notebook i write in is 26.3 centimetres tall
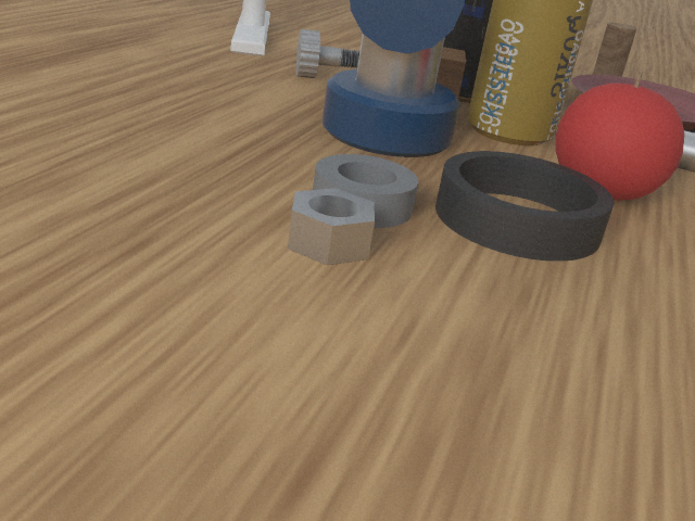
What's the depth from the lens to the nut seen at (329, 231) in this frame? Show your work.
Physical size ≈ 3.8 cm
Edges: (291, 220), (372, 232)
Size in pixels = √((372 − 291)² + (232 − 220)²) = 82 px
Focal length ≈ 750 px
Distance = focal length × physical size ÷ size in pixels = 750 × 3.8 ÷ 82 = 34.8 cm
